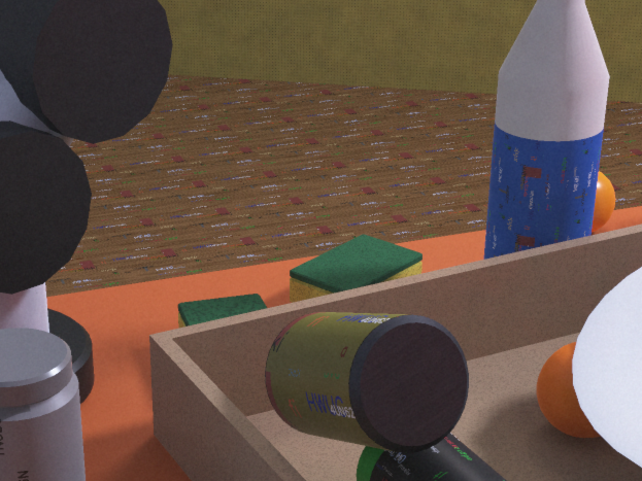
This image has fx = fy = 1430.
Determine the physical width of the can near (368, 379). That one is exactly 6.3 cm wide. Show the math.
Actual size = 6.3 cm (your figure)
No estimate is needed, so the answer is 6.3 cm.
